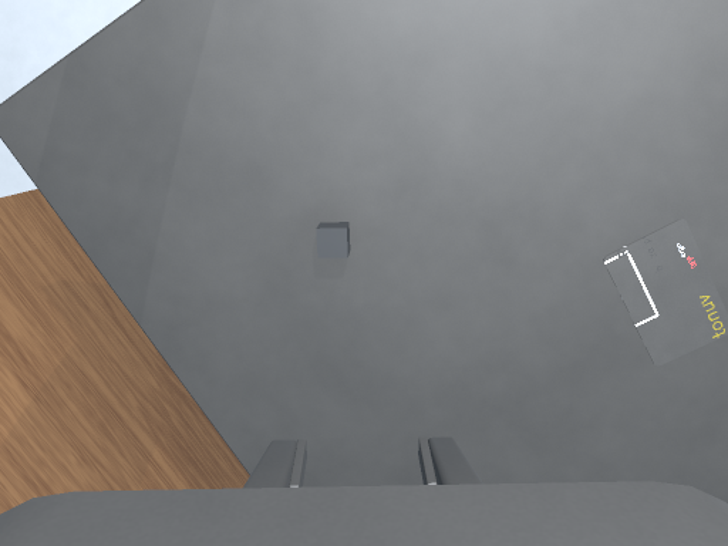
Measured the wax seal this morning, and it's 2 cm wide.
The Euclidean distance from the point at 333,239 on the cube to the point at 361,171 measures 4.7 cm.
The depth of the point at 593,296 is 38.6 cm.
